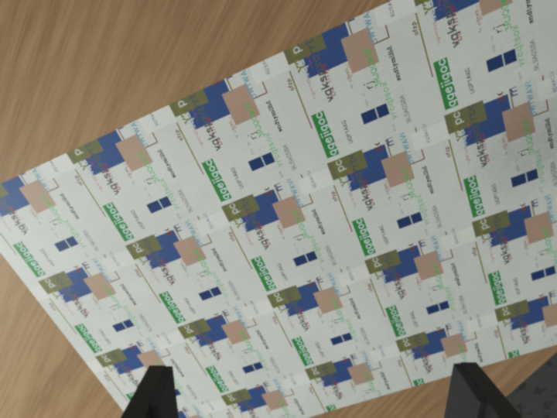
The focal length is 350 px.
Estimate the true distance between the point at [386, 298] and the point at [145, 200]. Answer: 5.6 in
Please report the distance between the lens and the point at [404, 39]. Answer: 6 in
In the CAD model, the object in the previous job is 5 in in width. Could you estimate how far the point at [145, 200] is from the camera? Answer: 7.1 in
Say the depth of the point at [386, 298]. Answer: 7.8 in
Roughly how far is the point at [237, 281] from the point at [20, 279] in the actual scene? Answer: 4.9 in
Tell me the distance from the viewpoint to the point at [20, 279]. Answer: 7.8 in
